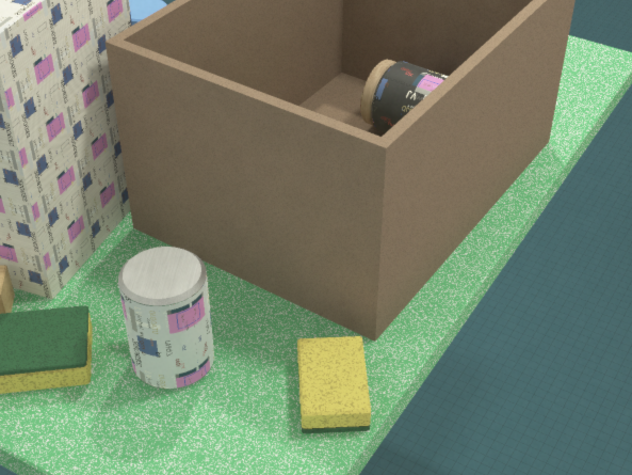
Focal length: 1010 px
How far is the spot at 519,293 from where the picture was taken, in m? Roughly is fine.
2.33 m
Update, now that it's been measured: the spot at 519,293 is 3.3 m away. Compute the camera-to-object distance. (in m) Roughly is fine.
3.3 m
